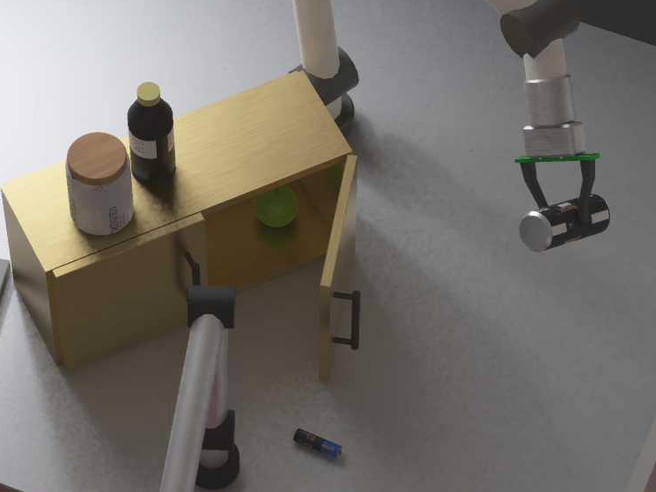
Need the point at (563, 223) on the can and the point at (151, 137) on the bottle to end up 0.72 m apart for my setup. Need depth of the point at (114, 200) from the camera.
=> 3.9 m
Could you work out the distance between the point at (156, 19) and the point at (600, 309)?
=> 0.81 m
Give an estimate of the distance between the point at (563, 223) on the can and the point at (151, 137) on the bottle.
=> 0.54 m
